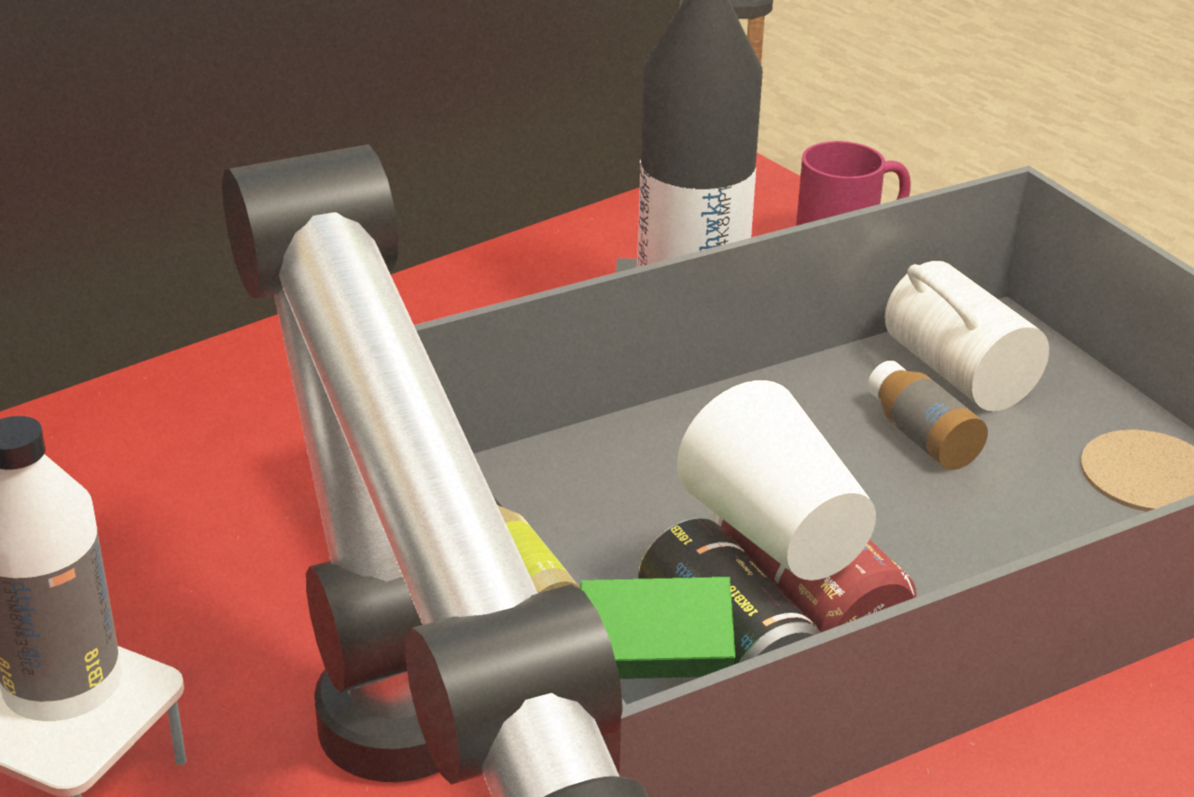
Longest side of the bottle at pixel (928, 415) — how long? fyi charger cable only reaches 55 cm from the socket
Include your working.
Distance ≈ 132.9 cm
Endpoints: (875, 369), (977, 456)
Size in the image = √((977 - 875)² + (456 - 369)²) = 134 px
Focal length ≈ 1800 px
Real size = distance × size in the image / focal length = 132.9 × 134 / 1800 = 9.9 cm
